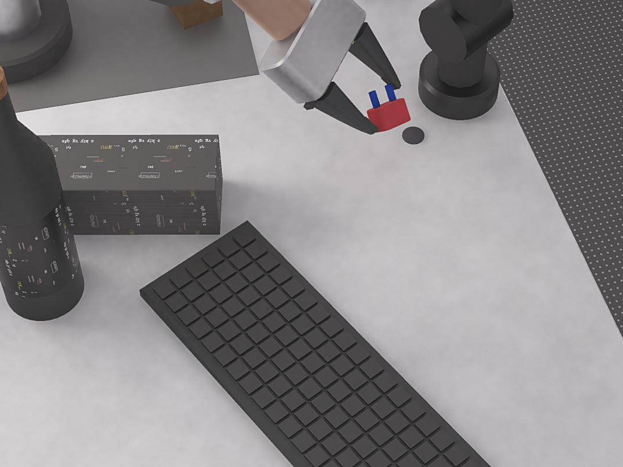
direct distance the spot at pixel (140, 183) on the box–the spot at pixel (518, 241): 0.37 m
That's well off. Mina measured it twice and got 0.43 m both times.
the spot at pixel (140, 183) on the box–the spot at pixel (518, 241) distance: 0.43 m
